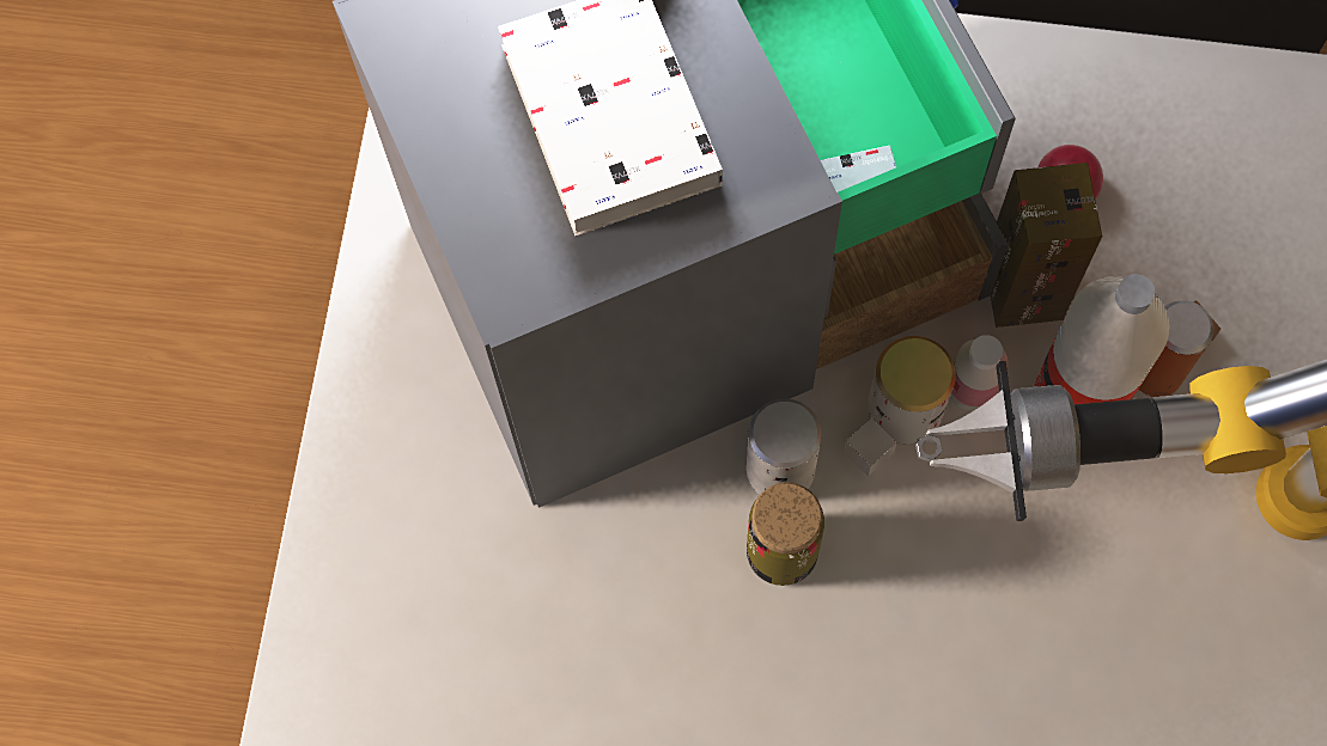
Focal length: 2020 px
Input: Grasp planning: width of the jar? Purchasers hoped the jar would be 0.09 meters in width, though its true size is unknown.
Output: 0.06 meters
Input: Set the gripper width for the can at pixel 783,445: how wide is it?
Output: 0.06 meters
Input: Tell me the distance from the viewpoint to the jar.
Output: 1.78 meters
